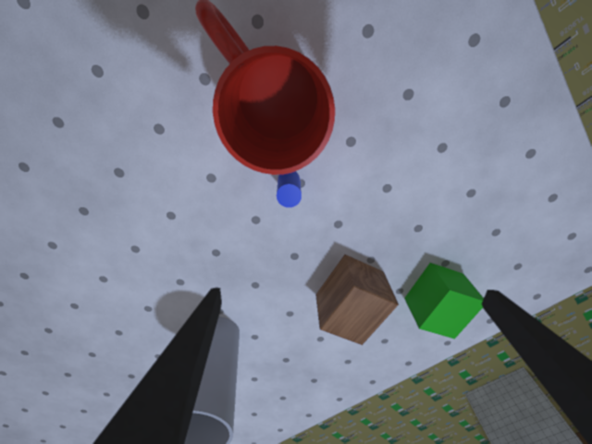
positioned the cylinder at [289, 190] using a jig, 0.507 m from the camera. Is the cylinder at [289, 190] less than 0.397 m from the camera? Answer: nope
